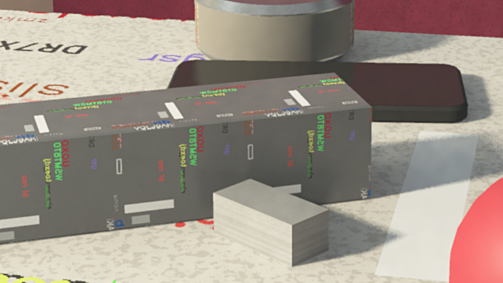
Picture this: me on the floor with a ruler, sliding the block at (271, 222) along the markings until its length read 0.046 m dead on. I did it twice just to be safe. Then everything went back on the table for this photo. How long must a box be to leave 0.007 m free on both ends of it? Going by the figure you gave, it's 0.06 m.
